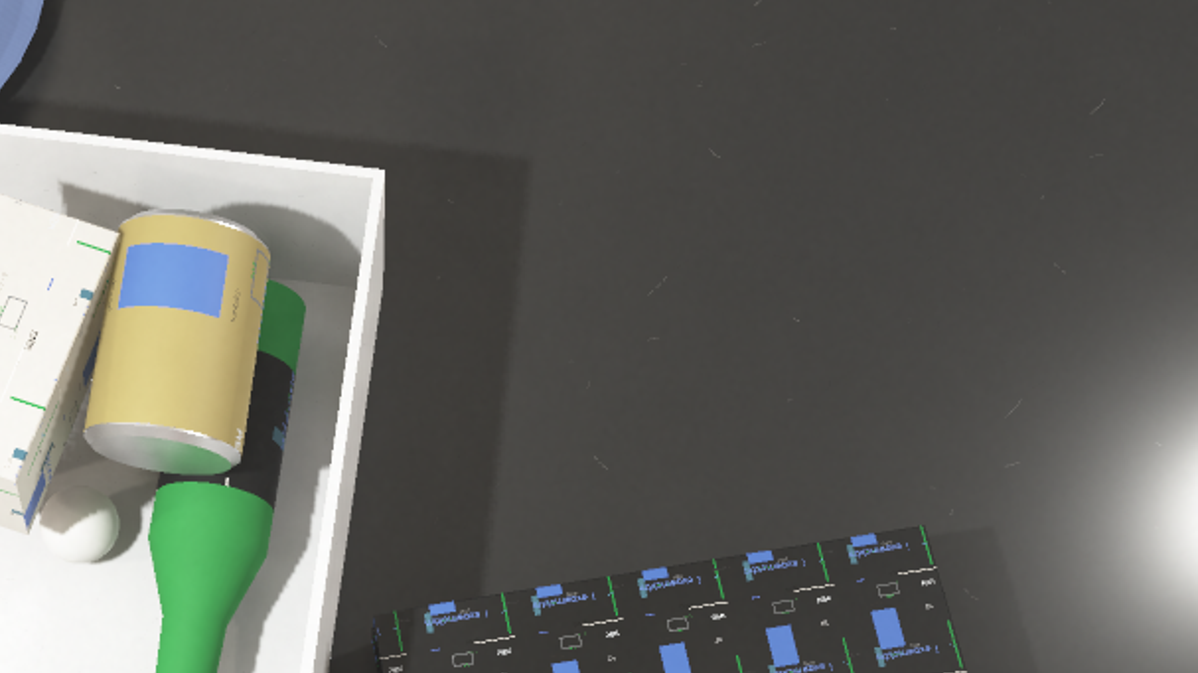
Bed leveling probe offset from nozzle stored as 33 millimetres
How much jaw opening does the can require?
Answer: 72 millimetres
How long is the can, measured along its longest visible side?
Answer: 123 millimetres
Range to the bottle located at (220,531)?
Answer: 806 millimetres
